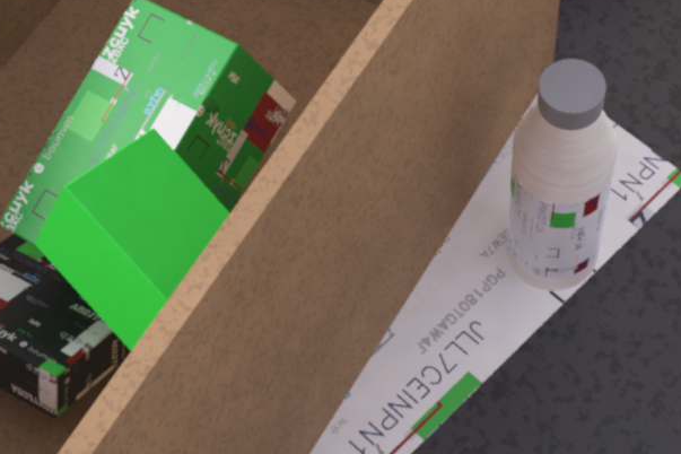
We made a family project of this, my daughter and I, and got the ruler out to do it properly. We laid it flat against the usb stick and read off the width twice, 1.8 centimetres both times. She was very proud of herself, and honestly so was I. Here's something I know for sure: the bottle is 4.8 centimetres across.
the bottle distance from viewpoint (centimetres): 60.5
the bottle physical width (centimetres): 4.8
